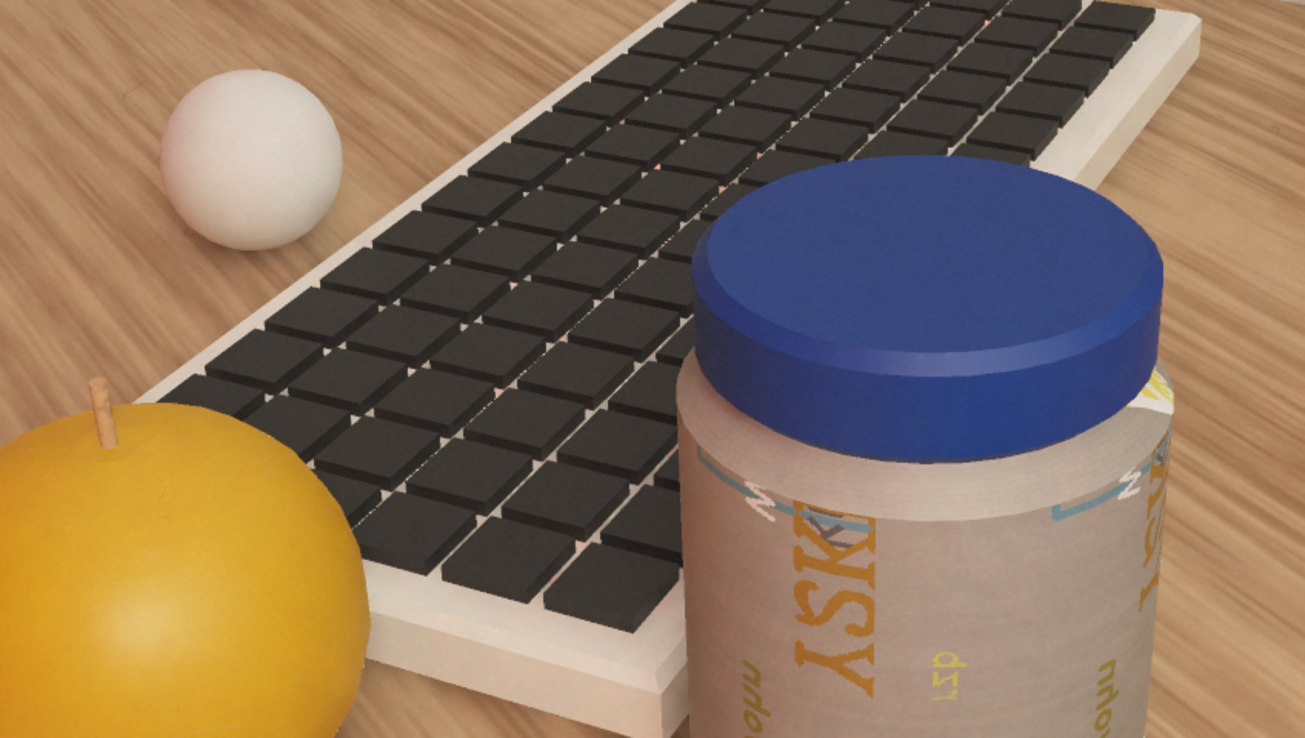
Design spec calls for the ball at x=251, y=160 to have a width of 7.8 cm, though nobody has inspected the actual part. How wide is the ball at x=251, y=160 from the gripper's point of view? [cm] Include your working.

Depth ≈ 48.9 cm
Endpoints: (160, 159), (342, 159)
Apparent size = 342 − 160 = 182 px
Focal length ≈ 2250 px
Actual size = depth × apparent size ÷ focal length = 48.9 × 182 ÷ 2250 = 4.0 cm
